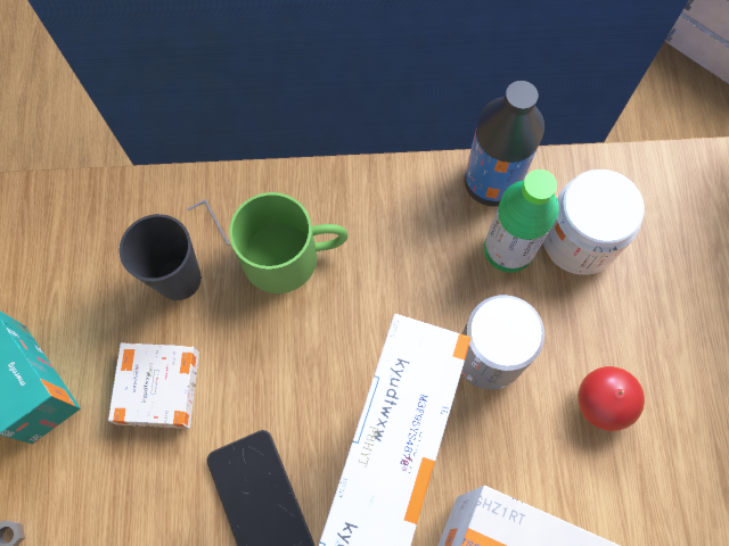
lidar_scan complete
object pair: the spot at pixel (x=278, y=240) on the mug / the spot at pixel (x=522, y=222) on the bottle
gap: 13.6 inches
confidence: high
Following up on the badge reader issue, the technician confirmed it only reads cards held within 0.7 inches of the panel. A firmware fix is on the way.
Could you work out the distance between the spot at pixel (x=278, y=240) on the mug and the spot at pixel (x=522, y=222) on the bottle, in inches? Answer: 13.6 inches.
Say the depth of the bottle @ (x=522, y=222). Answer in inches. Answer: ~36.2 inches.
